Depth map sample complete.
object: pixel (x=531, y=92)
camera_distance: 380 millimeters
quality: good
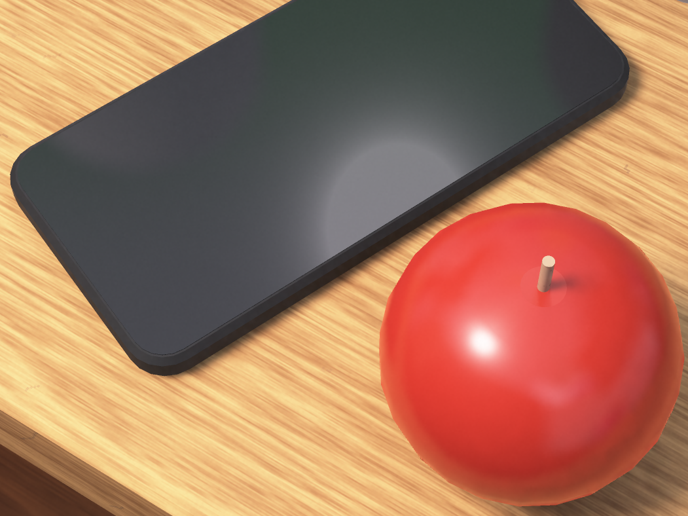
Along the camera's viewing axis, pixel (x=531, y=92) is 380 millimeters out.
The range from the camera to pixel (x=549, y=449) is 306 millimeters.
